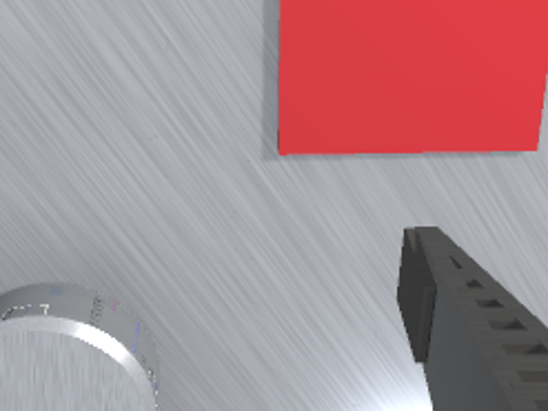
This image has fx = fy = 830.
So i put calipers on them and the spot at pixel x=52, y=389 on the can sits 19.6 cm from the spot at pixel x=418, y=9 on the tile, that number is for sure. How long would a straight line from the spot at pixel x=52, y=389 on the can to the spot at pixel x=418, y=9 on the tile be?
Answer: 19.6 cm.
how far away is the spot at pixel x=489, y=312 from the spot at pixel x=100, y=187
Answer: 22.7 cm.
